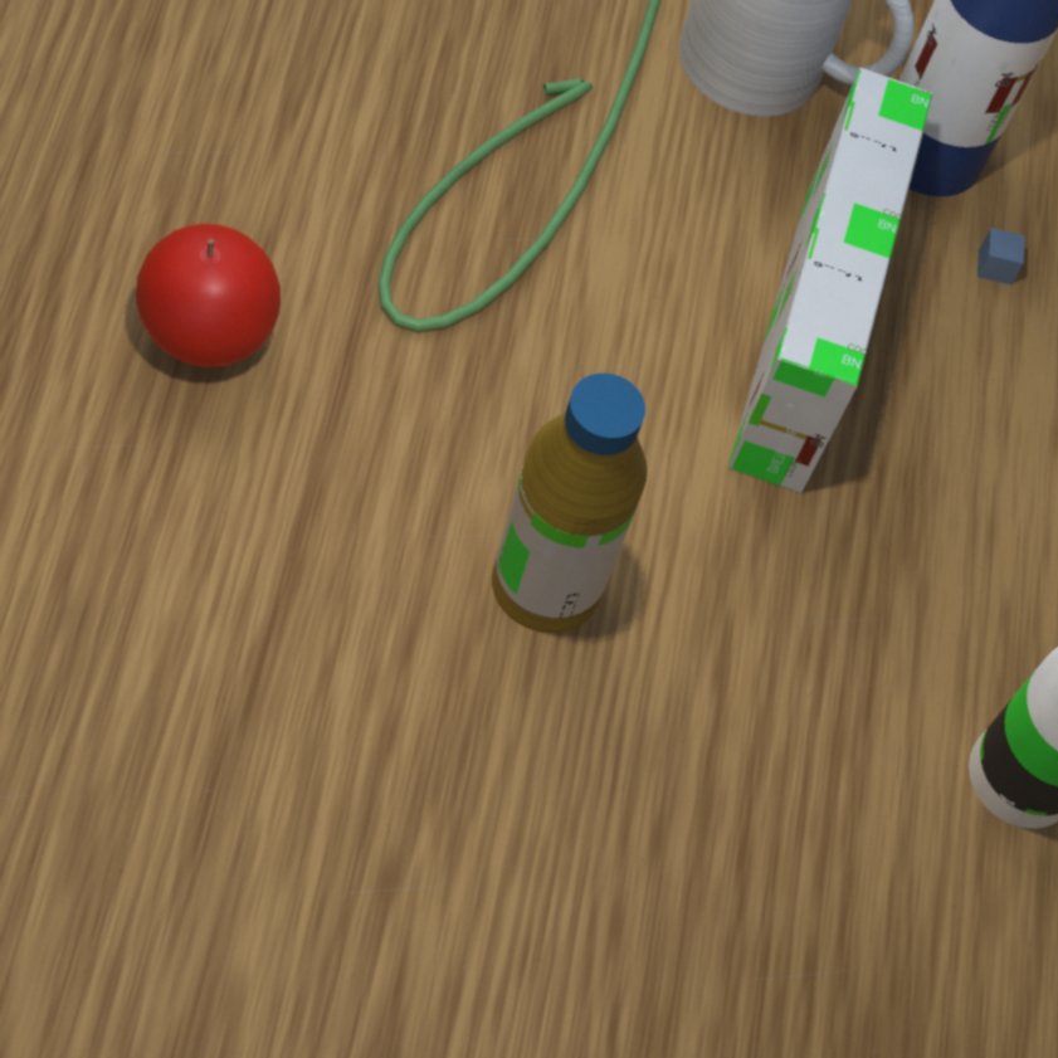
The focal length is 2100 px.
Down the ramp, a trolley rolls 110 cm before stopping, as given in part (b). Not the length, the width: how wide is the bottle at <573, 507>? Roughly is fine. 5 cm
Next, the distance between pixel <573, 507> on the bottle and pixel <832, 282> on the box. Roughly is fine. 18 cm
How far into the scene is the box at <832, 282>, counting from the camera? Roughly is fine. 94 cm
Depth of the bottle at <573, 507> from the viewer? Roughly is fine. 84 cm
